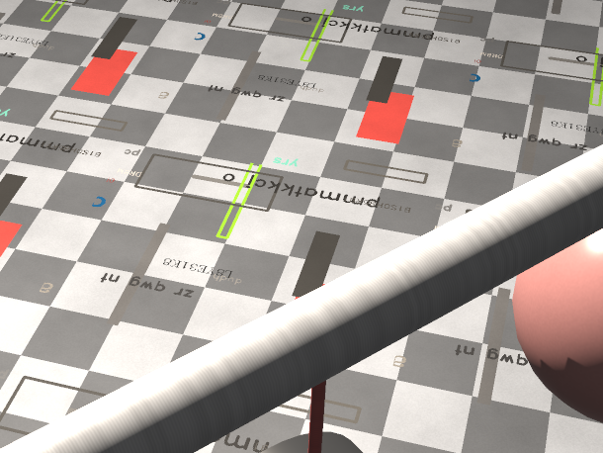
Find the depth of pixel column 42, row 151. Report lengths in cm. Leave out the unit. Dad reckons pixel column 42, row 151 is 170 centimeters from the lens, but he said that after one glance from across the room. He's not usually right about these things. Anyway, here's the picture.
66.2
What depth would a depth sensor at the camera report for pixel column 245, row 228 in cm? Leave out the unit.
61.6
